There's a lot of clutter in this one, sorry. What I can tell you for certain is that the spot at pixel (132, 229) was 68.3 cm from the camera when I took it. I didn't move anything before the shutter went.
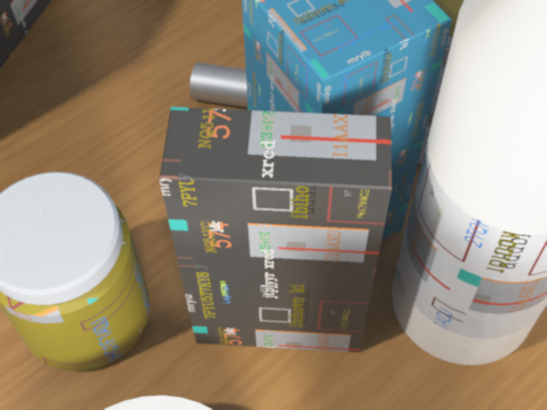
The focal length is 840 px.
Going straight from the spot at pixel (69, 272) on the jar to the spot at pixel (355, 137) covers 19.8 cm.
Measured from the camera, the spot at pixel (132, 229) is 68.3 cm away.
